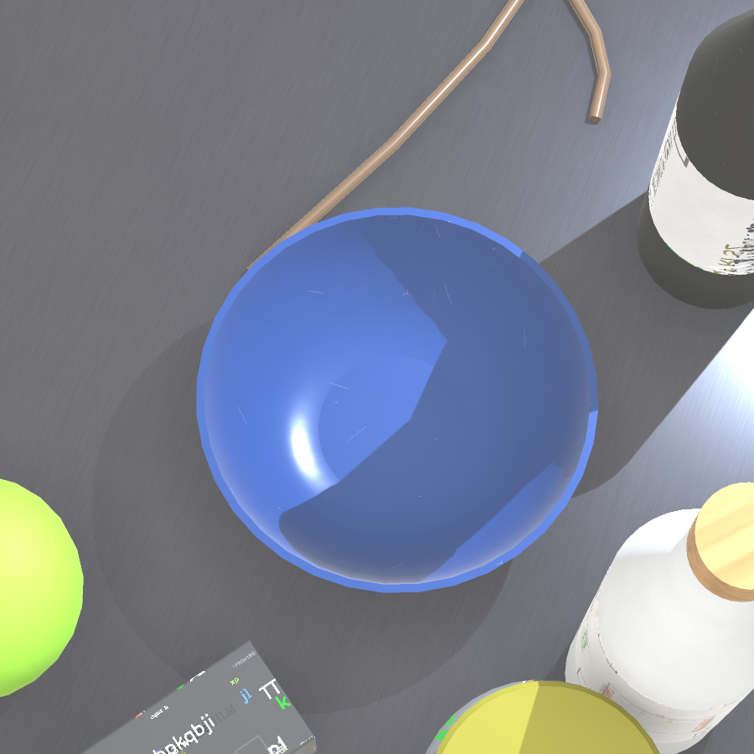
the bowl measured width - 14.4 centimetres
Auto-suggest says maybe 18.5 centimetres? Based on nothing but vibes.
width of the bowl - 14.4 centimetres
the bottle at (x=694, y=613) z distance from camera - 67.5 centimetres
